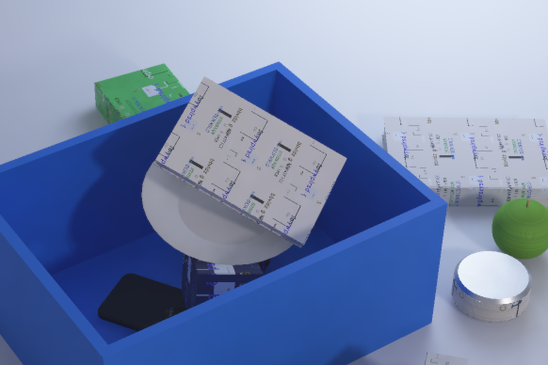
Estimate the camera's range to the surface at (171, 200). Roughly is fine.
Approx. 1.6m.
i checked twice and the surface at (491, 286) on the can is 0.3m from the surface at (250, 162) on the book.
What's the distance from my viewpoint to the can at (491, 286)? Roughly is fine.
Approx. 1.6m.
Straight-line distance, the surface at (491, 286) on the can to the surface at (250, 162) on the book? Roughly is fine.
0.3m.
